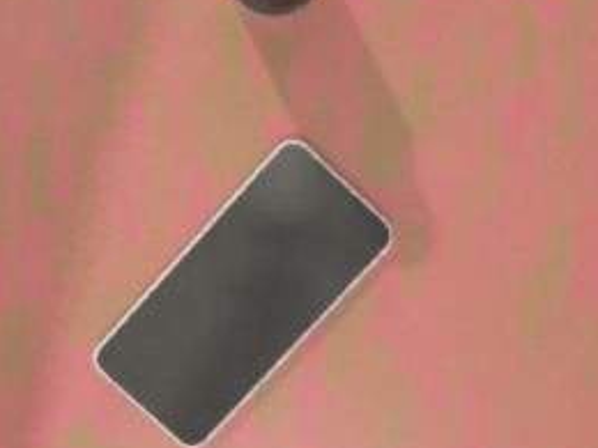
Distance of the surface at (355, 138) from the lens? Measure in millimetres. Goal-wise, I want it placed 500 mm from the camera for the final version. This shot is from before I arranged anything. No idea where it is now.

About 416 mm.

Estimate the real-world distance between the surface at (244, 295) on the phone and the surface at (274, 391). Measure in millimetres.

About 52 mm.

